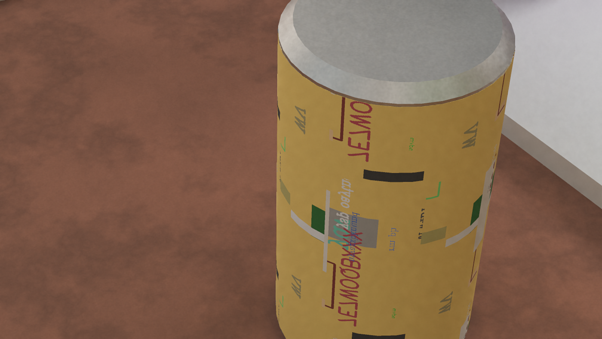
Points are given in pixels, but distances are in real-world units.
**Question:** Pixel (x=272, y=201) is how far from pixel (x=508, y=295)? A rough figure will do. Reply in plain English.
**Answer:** About 10 cm apart.

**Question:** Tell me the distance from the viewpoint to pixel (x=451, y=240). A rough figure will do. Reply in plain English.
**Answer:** That's 35 cm.

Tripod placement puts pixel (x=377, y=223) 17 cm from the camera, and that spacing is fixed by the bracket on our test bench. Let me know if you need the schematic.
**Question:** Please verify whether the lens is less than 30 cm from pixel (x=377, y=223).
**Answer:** yep

